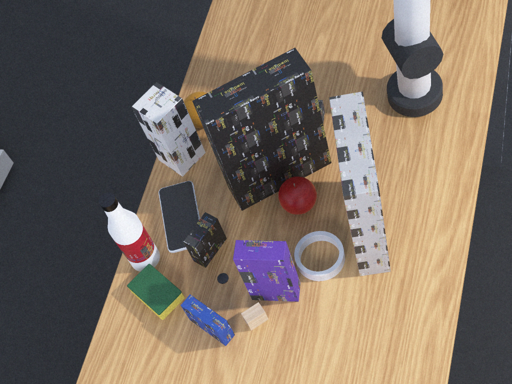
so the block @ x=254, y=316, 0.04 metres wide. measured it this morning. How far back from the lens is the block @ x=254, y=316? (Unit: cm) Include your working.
True size ~ 4.0 cm, as given
Endpoints: (245, 322), (263, 310)
Apparent size = sqrt((263 - 245)**2 + (322 - 310)**2) = 22 px
Focal length ~ 900 px
Distance from the camera = focal length * true size / apparent size = 900 * 4.0 / 22 = 163.6 cm
